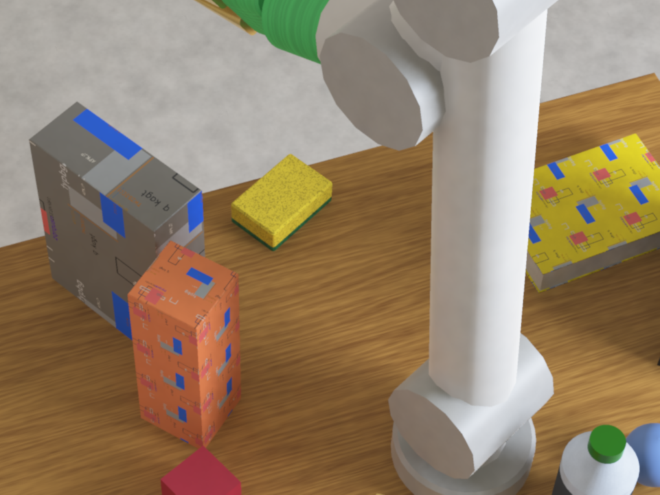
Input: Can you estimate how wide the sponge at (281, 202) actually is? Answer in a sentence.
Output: The span of the sponge at (281, 202) from edge to edge is 0.06 m.
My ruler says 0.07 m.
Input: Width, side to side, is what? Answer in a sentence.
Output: Width-wise, the sponge at (281, 202) comes in at 0.07 m.
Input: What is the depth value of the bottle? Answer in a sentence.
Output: The bottle has a depth from the camera of 1.6 m.
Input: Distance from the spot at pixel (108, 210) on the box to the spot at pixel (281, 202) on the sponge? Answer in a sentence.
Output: Measured in 3D, the distance from the spot at pixel (281, 202) on the sponge to the spot at pixel (108, 210) on the box is 0.29 m.
